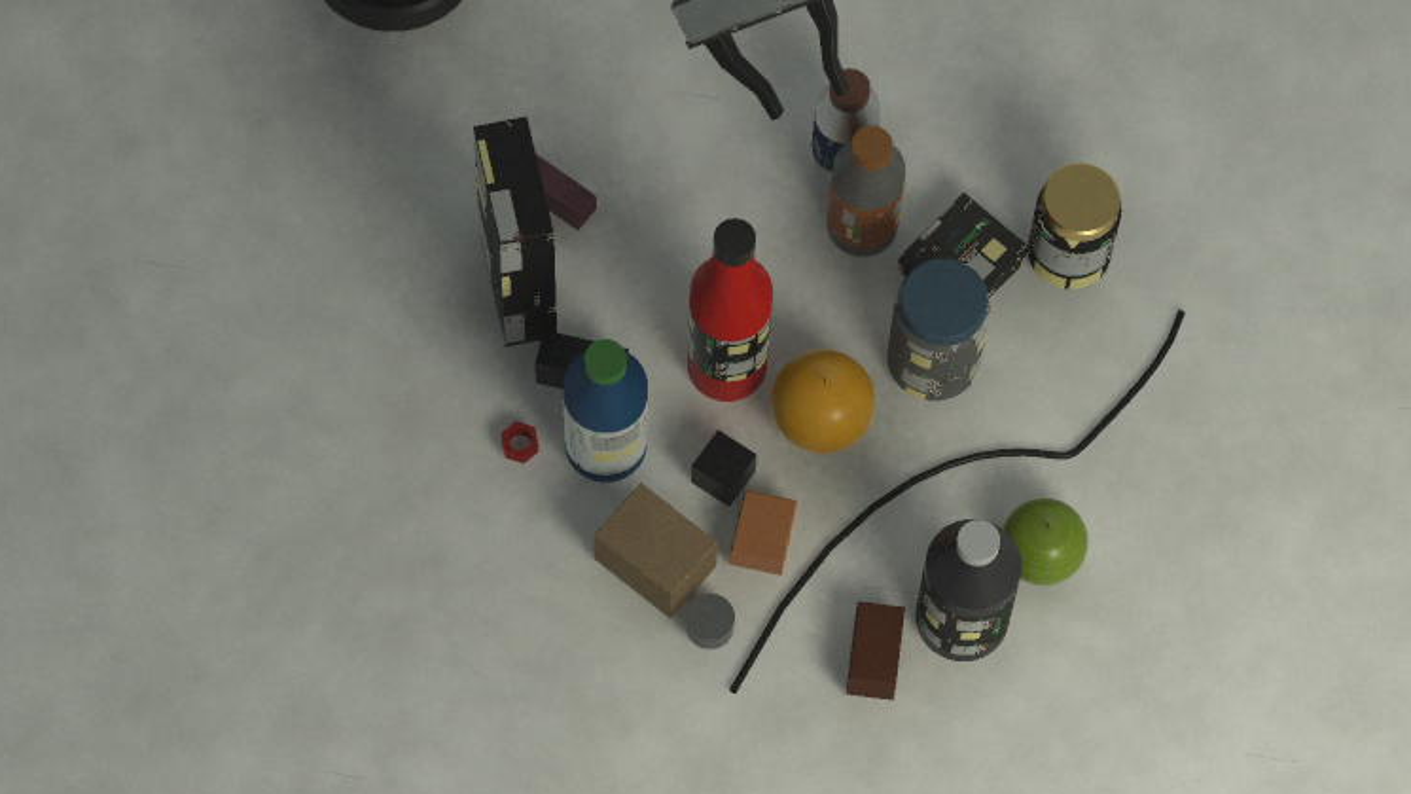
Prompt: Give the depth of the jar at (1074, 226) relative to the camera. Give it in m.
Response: Maybe 3.38 m.

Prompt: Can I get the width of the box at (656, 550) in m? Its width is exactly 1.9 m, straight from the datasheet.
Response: 1.9 m can't be right. It looks like about 0.08 m.

